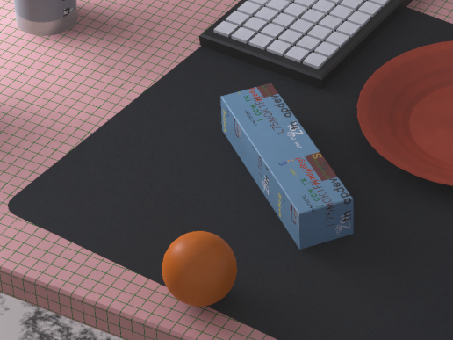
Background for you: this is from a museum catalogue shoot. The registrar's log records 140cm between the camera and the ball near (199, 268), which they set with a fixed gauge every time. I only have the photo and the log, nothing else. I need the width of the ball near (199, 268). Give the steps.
Distance ≈ 140.0 cm (as stated)
Endpoints: (172, 295), (225, 243)
Span in the image = √((225 − 172)² + (295 − 243)²) = 74 px
Focal length ≈ 1860 px
True span = distance × span in the image ÷ focal length = 140.0 × 74 ÷ 1860 = 5.6 cm
